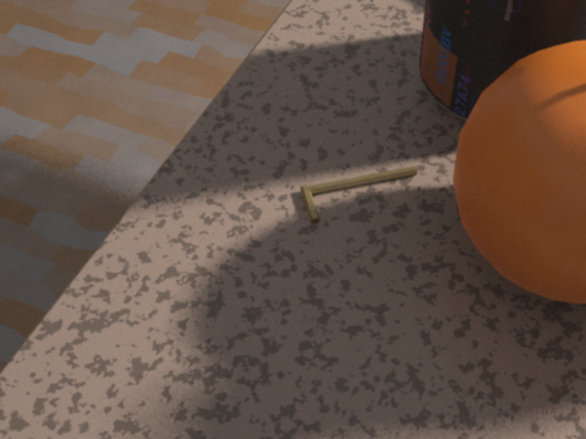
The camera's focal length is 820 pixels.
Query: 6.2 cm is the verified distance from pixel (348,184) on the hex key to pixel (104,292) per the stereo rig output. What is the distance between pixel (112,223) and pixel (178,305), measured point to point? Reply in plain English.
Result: 73.8 cm
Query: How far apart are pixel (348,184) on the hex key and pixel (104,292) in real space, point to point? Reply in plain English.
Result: That's given as 6.2 cm.
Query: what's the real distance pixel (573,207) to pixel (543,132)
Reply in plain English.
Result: 1.4 cm
